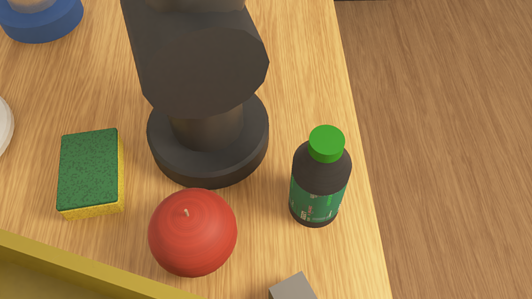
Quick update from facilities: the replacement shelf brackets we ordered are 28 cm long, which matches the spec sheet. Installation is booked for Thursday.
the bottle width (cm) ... 5
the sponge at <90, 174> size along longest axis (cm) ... 9.1
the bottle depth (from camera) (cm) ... 38
